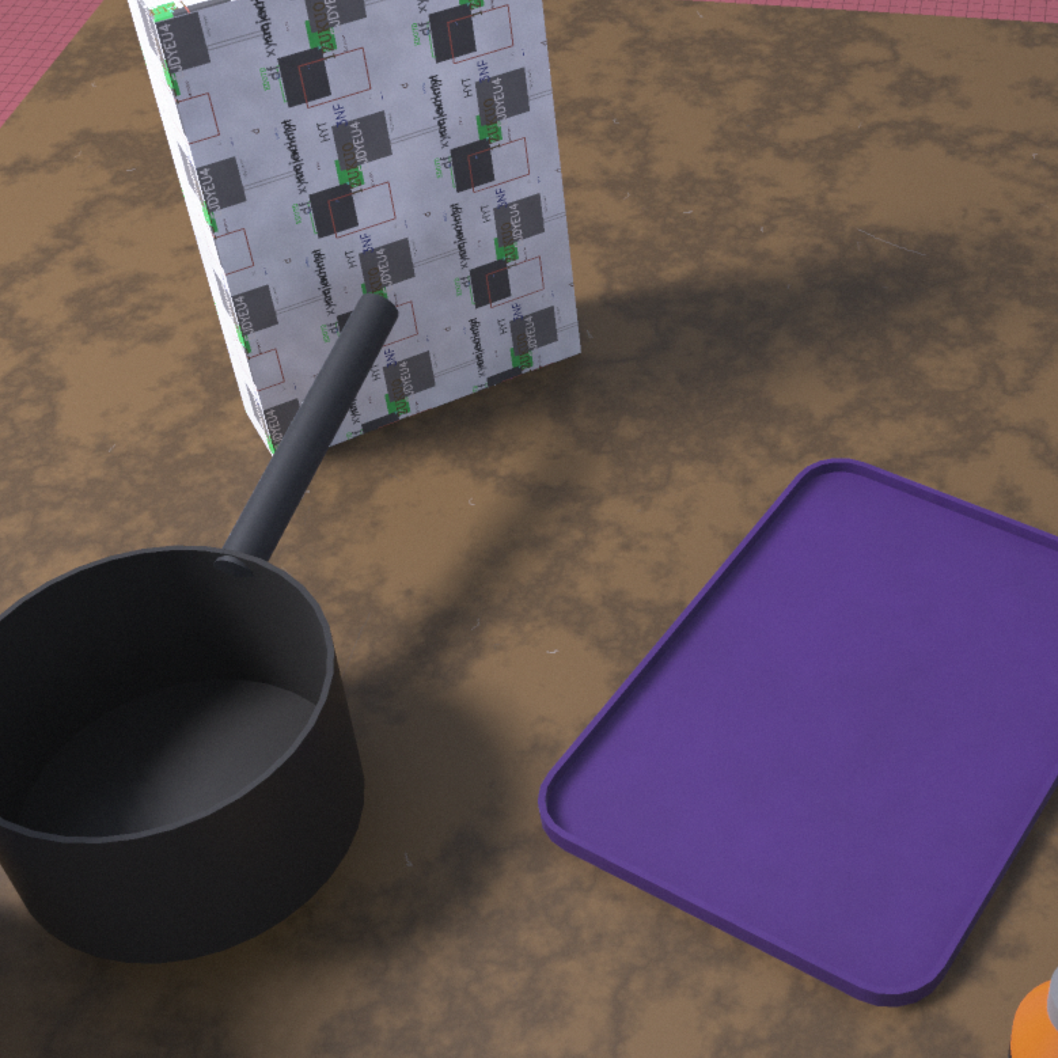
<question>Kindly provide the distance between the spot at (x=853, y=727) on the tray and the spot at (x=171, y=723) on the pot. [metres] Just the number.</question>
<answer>0.34</answer>
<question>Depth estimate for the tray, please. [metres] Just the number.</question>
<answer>0.89</answer>
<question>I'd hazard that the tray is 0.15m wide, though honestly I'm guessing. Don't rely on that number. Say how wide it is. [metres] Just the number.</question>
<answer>0.21</answer>
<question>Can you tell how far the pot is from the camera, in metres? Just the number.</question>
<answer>0.9</answer>
